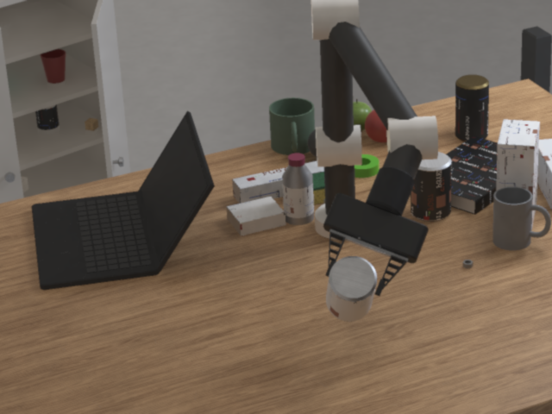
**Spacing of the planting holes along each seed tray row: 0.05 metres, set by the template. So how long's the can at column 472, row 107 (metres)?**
About 0.12 metres.

